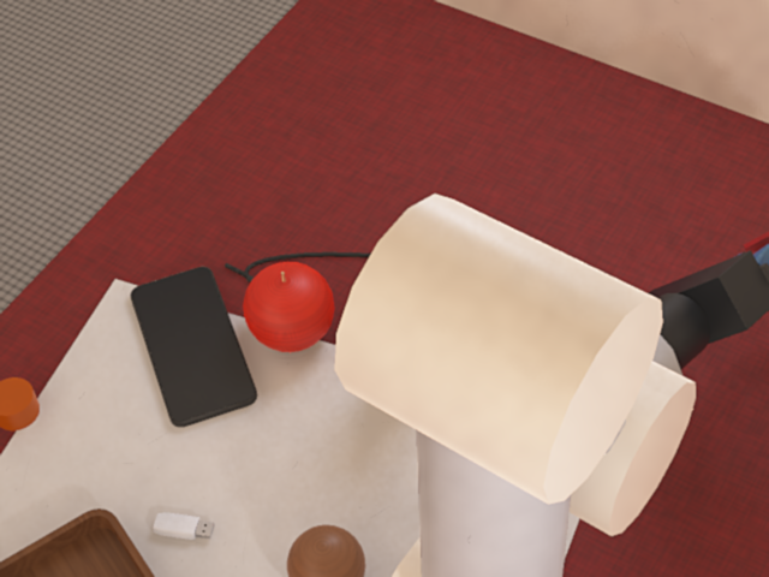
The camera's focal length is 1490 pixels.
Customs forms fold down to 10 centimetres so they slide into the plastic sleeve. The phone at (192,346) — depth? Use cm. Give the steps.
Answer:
Actual span ≈ 7.1 cm
Opposite edges: (151, 360), (234, 332)
Apparent span = √((234 - 151)² + (360 - 332)²) = 88 px
Distance = focal length × actual span / apparent span = 1490 × 7.1 / 88 = 120.2 cm
